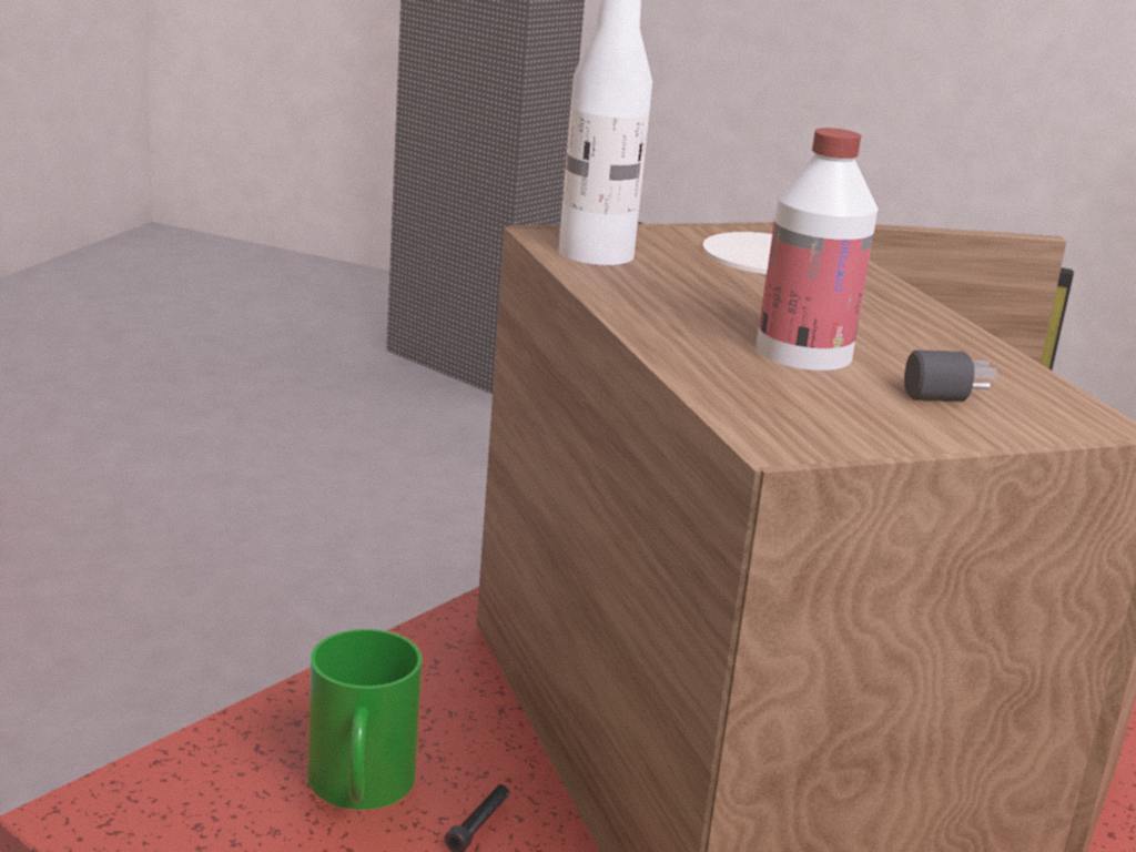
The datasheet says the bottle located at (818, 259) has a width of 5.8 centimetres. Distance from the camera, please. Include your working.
Actual span ≈ 5.8 cm (from the question)
Endpoints: (771, 240), (869, 256)
Span in the image = √((869 − 771)² + (256 − 240)²) = 99 px
Focal length ≈ 1520 px
Depth = focal length × actual span ÷ span in the image = 1520 × 5.8 ÷ 99 = 89.1 cm
